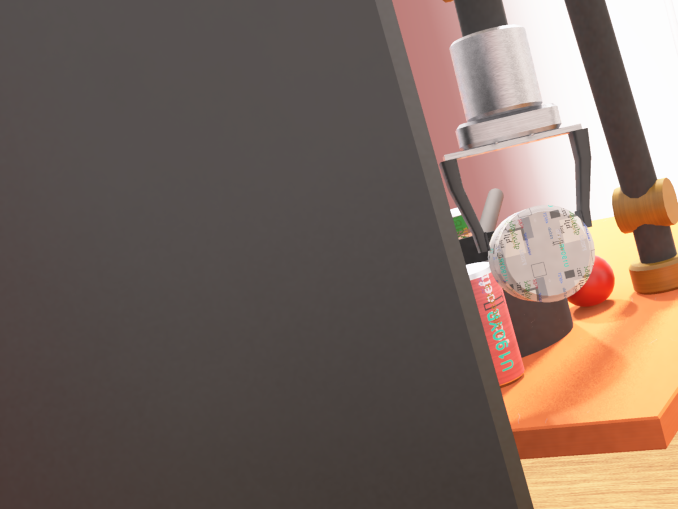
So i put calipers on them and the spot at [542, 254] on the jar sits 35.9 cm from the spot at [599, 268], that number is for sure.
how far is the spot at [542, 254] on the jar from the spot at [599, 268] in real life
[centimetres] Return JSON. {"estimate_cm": 35.9}
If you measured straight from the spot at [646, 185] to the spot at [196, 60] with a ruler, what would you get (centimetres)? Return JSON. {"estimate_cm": 76}
